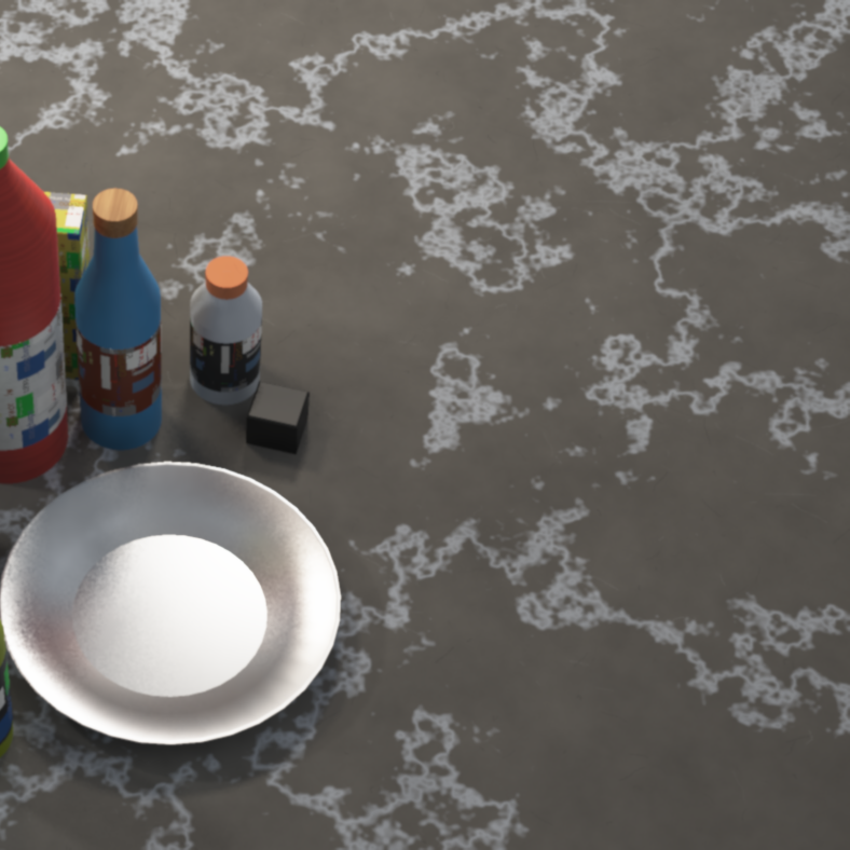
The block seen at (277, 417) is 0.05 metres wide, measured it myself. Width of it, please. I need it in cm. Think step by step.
Physical size ≈ 5.0 cm, as given
So the width is 5.0 cm.
